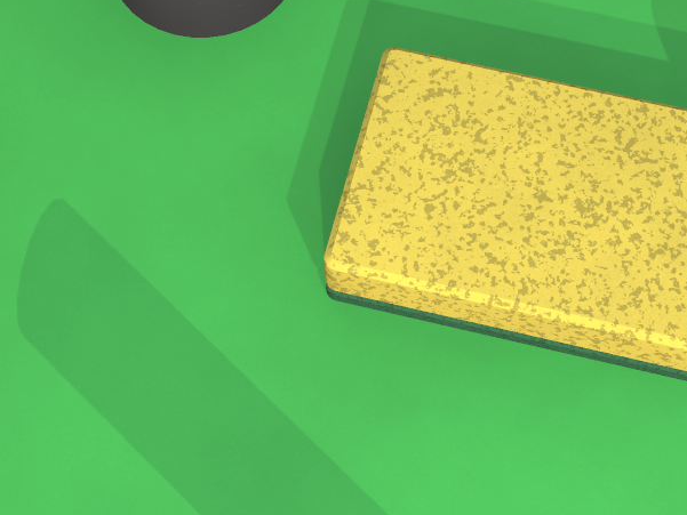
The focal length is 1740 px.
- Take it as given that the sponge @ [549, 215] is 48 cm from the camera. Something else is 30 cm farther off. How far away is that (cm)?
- 78 cm.
